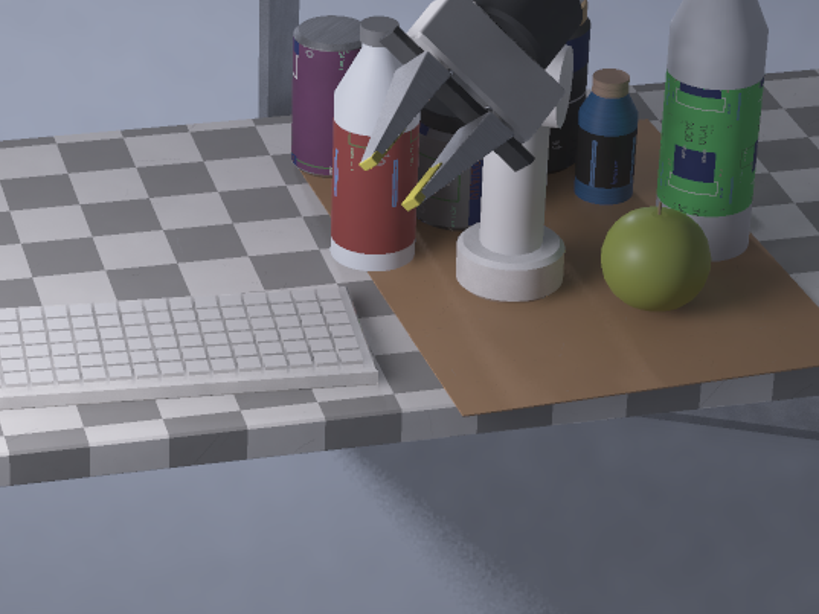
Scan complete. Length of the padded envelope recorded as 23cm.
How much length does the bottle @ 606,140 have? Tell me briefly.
11cm.

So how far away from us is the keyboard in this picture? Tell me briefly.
Close to 232cm.

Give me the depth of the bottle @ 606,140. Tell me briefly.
Close to 254cm.

